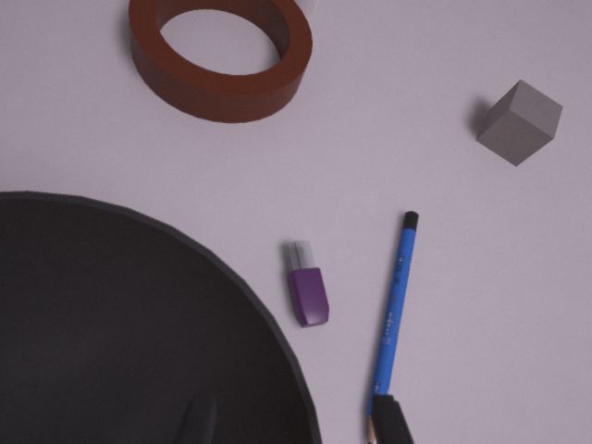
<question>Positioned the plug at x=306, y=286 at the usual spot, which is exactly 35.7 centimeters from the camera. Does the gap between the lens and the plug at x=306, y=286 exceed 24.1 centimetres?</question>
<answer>yes</answer>
